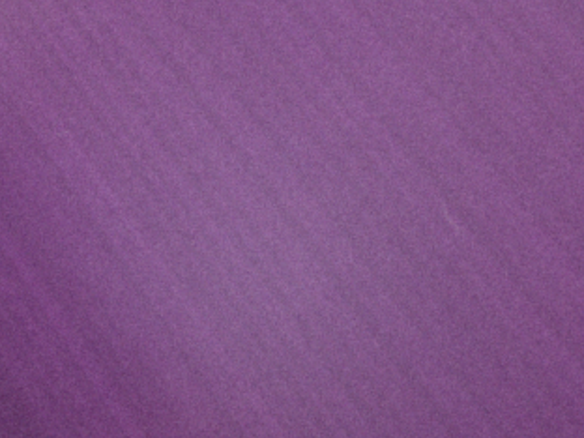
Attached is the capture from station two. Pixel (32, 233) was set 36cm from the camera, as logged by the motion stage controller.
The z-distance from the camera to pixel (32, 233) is 36cm.
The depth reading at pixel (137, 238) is 33.9cm.
